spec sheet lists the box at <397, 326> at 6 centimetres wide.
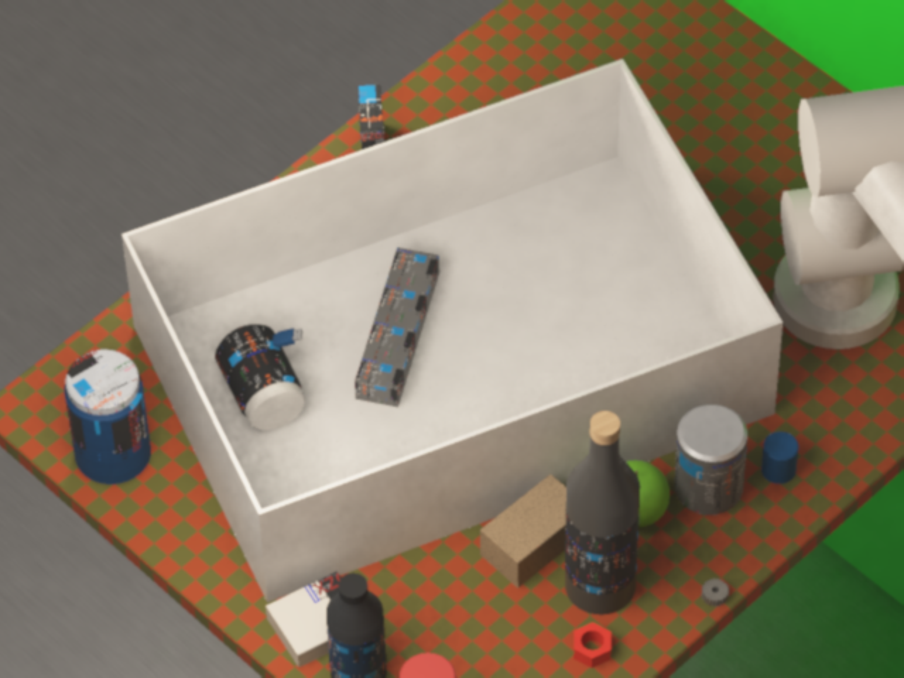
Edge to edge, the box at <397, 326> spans 6 centimetres.
